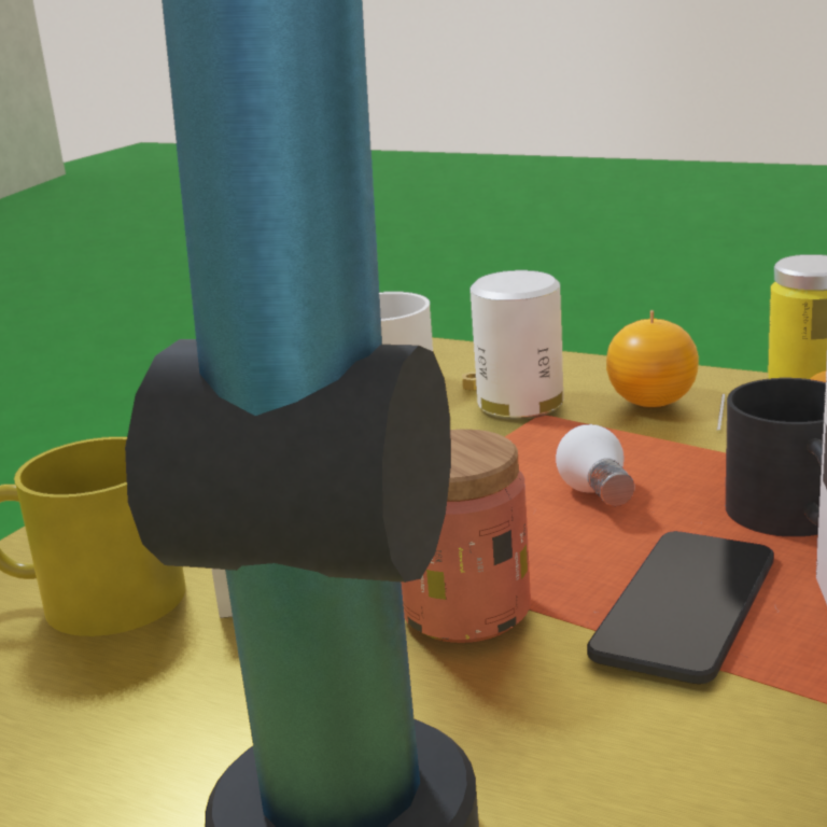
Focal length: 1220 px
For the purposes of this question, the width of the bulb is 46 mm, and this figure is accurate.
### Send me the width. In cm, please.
4.6 cm

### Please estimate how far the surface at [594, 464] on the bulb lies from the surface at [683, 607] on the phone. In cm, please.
15.8 cm

